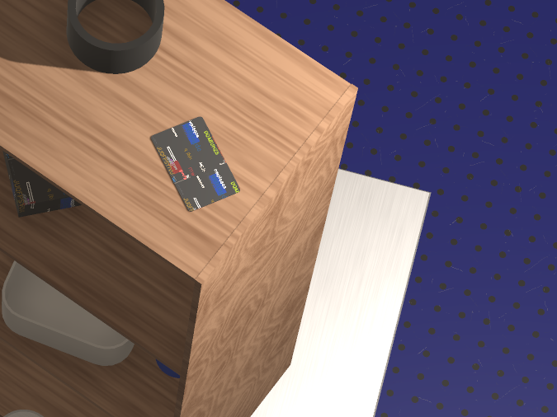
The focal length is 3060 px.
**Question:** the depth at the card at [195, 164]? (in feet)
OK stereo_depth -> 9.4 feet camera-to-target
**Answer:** 9.4 feet

